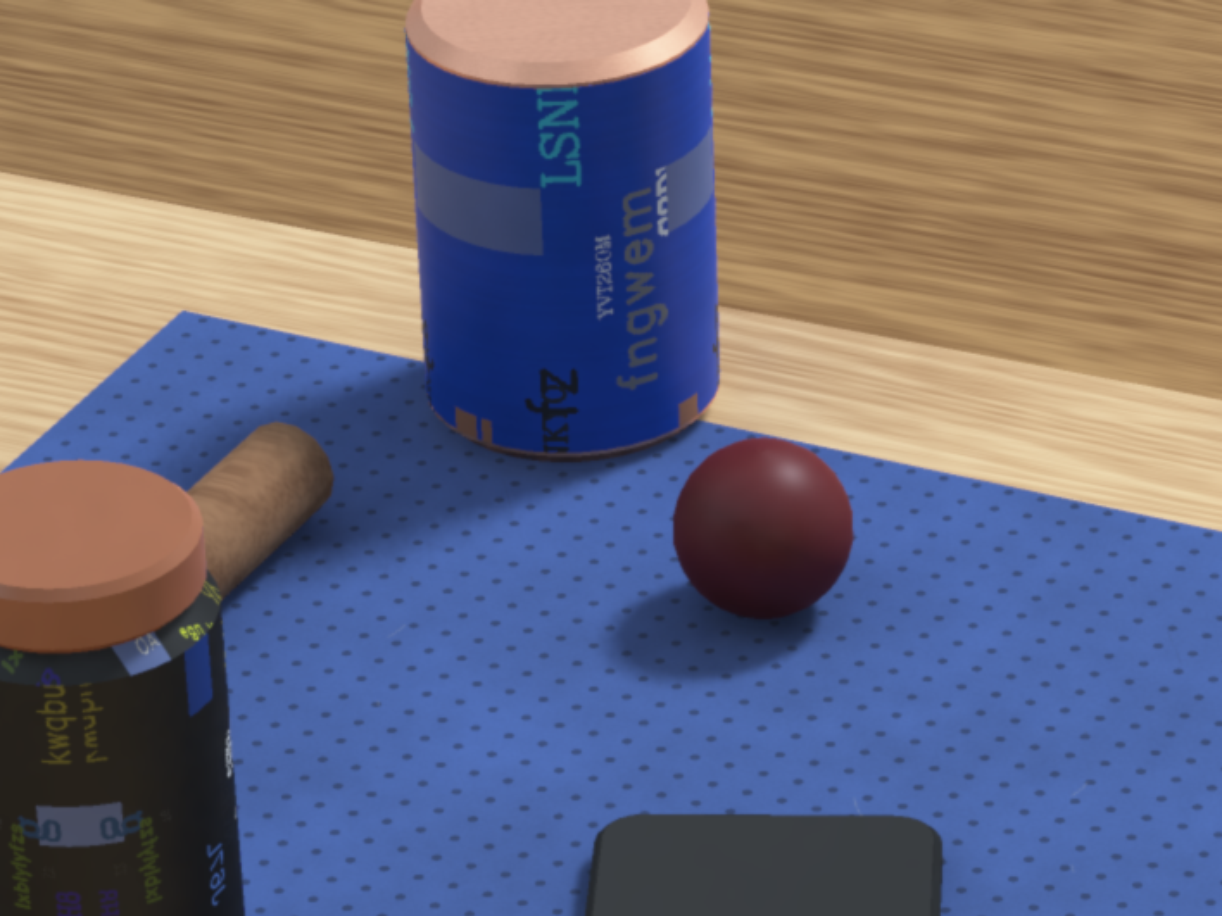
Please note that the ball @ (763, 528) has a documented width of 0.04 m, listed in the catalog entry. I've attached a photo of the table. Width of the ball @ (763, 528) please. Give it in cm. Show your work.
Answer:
Real size ≈ 4.0 cm (as stated)
Answer: 4.0 cm
